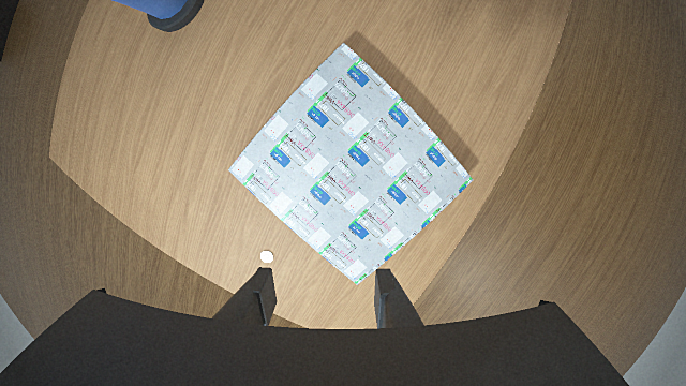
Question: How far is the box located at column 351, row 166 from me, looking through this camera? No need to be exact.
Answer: The depth is 0.28m.

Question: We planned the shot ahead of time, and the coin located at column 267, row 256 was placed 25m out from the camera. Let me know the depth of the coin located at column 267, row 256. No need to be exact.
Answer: Roughly 0.34m. The 25m figure must have the wrong number or unit.

